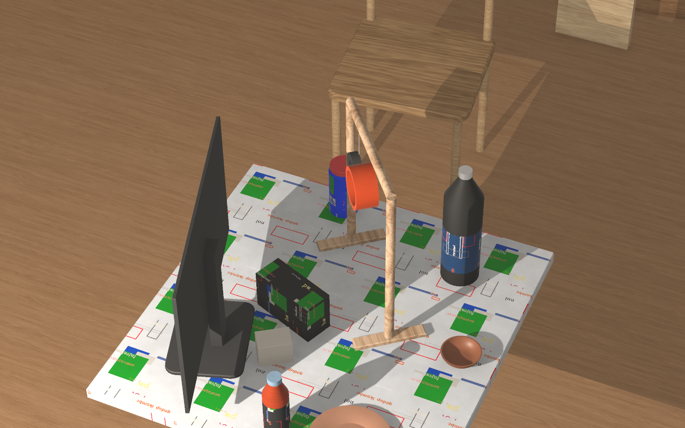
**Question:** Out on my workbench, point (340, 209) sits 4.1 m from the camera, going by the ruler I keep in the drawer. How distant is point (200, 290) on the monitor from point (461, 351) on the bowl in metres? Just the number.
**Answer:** 0.65

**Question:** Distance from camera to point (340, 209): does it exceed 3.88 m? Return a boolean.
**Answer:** true

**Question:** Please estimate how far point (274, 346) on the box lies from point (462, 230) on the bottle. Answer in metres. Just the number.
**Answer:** 0.53

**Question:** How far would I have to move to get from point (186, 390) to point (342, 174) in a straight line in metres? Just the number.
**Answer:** 0.79

